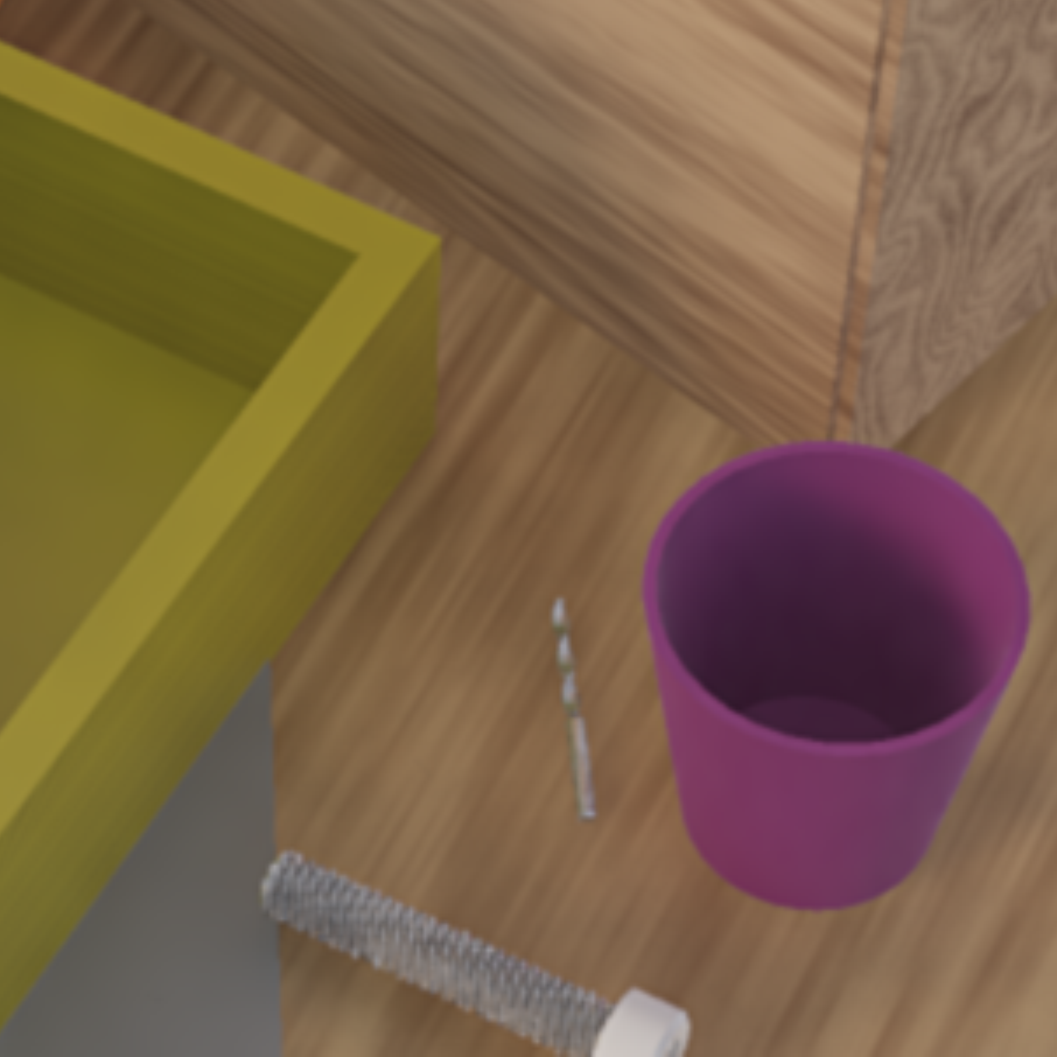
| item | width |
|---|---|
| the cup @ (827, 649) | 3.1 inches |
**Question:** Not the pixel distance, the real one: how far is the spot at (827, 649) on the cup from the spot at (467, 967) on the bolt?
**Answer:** About 4.9 inches

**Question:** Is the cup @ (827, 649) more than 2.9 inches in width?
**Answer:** Yes

